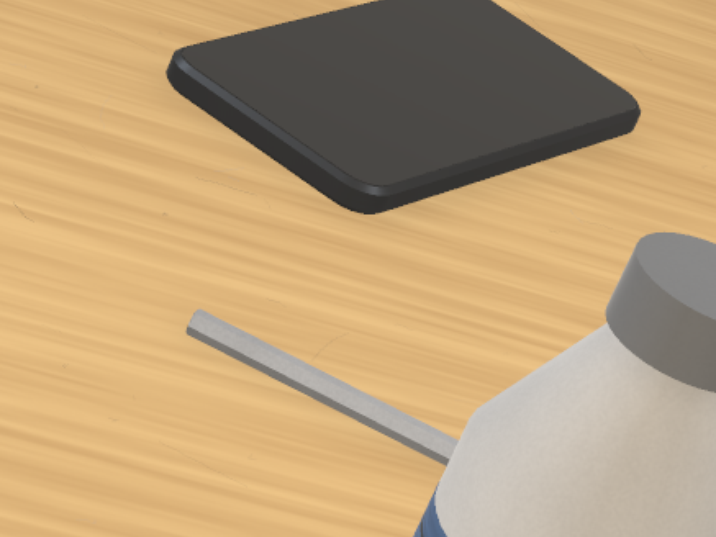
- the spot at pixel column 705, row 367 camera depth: 69.9 cm
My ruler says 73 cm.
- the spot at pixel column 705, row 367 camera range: 73 cm
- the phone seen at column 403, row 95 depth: 112.1 cm
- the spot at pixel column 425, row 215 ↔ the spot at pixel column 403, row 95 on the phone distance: 5 cm
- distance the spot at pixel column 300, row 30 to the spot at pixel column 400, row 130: 4.9 cm
